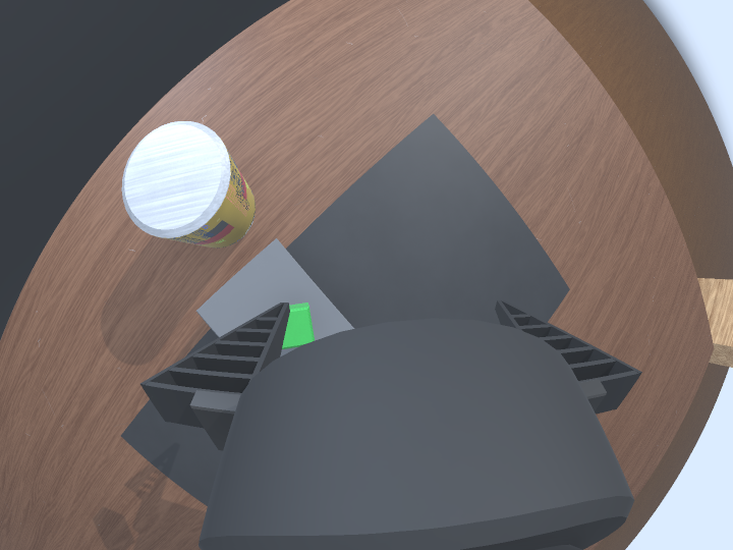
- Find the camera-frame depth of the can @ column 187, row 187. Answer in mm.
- Roughly 150 mm.
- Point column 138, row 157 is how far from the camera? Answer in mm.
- Roughly 143 mm.
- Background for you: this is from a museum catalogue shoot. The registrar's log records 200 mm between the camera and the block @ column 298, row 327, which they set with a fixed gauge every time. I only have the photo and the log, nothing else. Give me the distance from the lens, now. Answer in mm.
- 200 mm.
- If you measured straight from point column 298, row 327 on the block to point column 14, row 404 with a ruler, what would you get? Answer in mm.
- Roughly 406 mm.
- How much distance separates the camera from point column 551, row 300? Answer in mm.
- Roughly 347 mm.
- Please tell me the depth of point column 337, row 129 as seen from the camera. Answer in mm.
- Roughly 291 mm.
